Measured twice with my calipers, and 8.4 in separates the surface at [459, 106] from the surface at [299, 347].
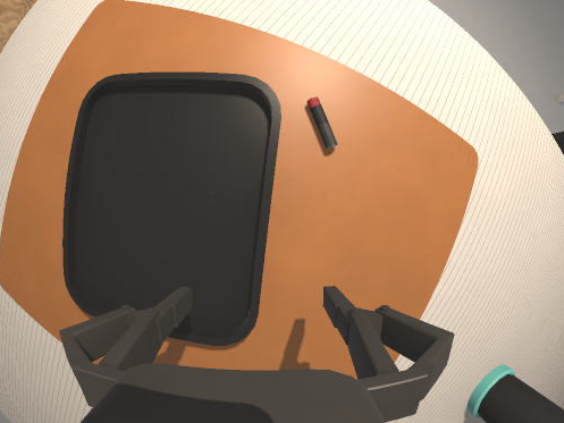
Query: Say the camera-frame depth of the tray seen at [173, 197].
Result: Roughly 5.8 in
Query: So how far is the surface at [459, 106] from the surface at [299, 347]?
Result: 8.4 in
